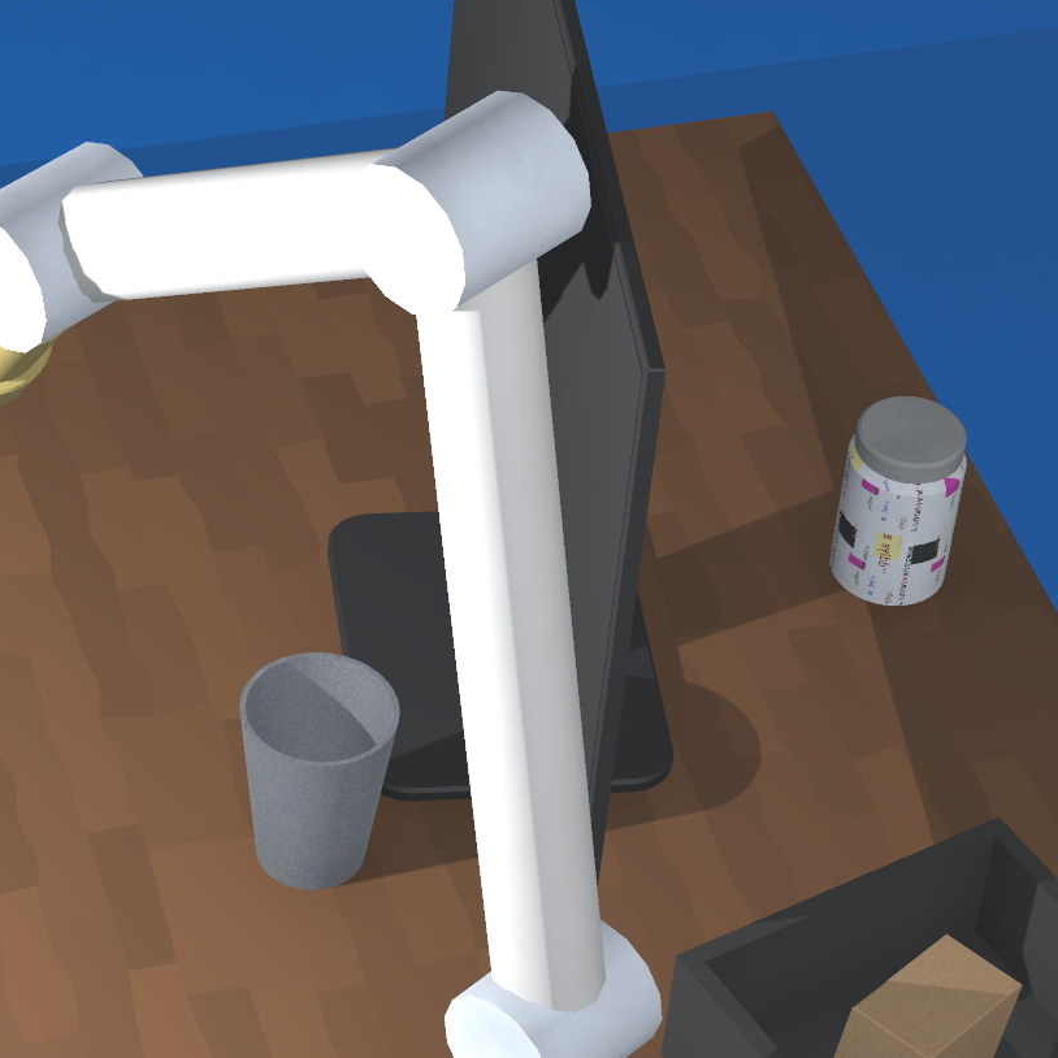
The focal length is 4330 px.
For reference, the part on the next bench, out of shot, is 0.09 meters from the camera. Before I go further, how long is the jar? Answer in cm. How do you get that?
Depth ≈ 241.1 cm
Endpoints: (878, 603), (919, 397)
Apparent size = √((919 − 878)² + (603 − 397)²) = 210 px
Physical size = depth × apparent size ÷ focal length = 241.1 × 210 ÷ 4330 = 11.7 cm
